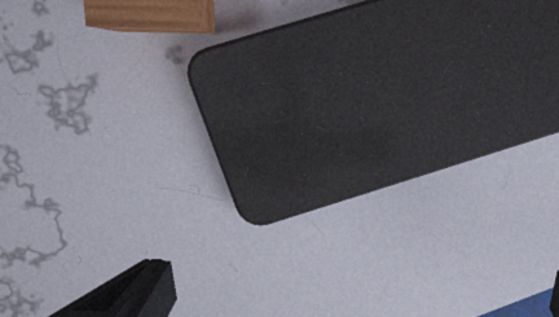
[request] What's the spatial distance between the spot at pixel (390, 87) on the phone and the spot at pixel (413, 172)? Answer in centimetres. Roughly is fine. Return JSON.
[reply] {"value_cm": 4}
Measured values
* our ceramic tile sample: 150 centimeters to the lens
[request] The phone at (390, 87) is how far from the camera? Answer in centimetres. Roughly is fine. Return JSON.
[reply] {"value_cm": 22}
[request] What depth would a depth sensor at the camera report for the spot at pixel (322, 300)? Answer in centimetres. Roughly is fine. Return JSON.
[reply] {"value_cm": 25}
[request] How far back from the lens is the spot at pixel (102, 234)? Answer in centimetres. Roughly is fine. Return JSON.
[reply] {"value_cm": 24}
